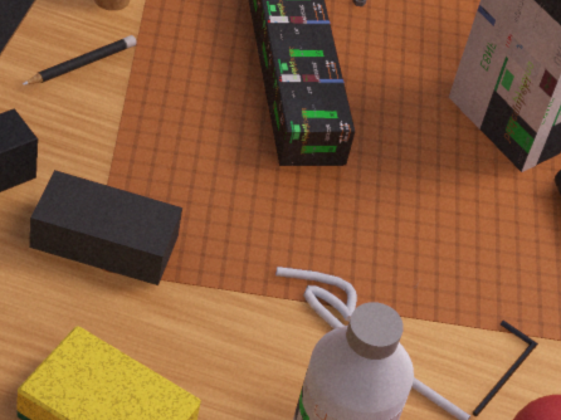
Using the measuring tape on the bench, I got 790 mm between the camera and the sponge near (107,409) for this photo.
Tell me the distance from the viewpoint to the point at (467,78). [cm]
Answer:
98.9cm.
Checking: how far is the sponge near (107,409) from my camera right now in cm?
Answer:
79cm.
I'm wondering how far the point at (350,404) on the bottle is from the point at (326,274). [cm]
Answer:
16.5cm.
